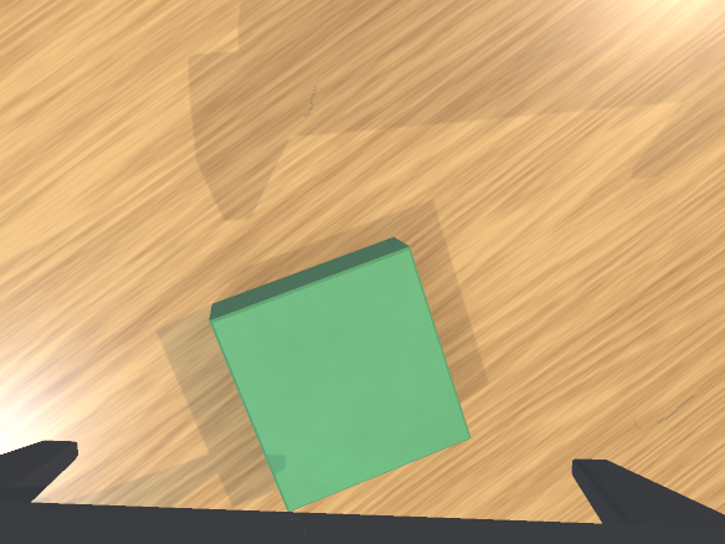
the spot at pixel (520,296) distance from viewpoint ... 227 mm
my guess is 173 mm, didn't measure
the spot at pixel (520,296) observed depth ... 227 mm
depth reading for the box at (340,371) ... 197 mm
